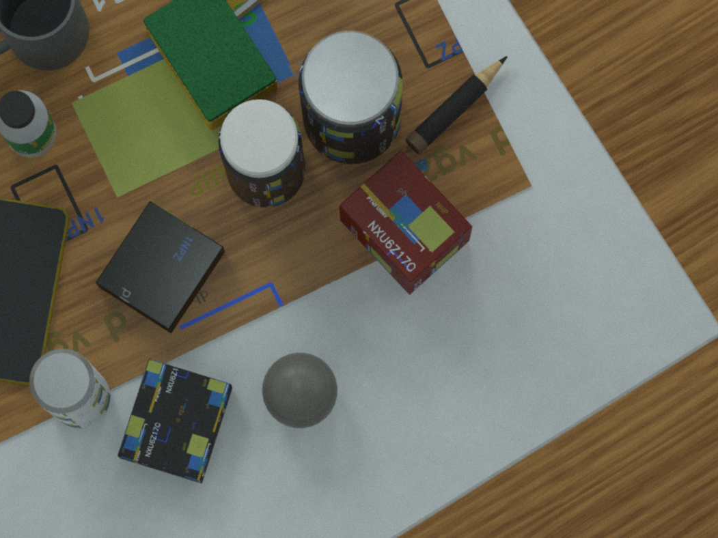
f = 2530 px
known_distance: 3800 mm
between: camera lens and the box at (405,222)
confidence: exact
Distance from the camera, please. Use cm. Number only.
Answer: 380
